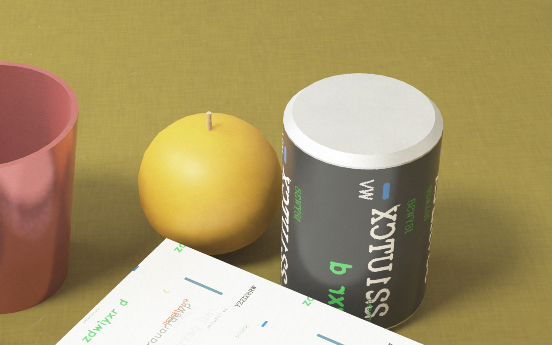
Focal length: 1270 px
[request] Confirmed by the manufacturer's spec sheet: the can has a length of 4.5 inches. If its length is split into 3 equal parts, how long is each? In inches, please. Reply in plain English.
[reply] Going by the figure you gave, it's 1.5 inches.
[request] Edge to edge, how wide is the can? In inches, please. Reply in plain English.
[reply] 2.8 inches wide.
